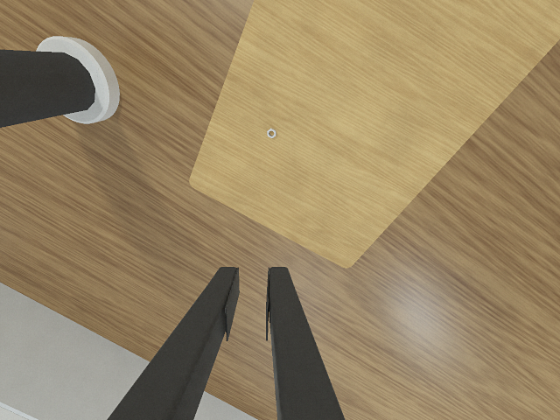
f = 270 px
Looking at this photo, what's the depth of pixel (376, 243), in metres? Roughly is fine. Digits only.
0.36
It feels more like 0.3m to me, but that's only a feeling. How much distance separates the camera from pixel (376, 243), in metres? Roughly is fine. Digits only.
0.36
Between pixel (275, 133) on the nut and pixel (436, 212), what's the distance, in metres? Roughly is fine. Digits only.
0.21
